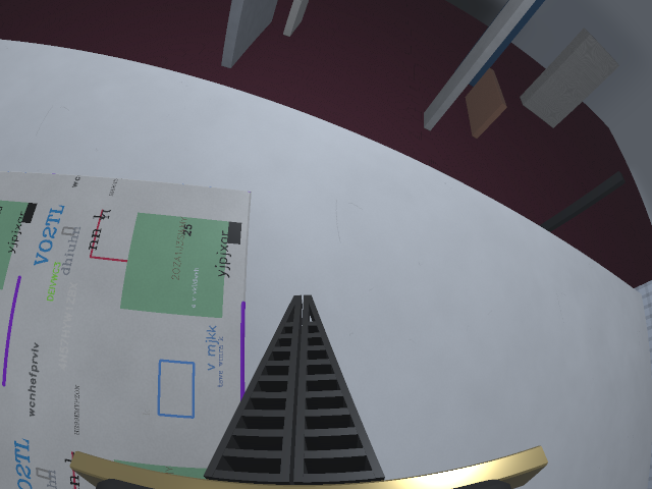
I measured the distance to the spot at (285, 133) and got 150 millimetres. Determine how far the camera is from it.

150 millimetres

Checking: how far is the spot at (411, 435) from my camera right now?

~108 millimetres

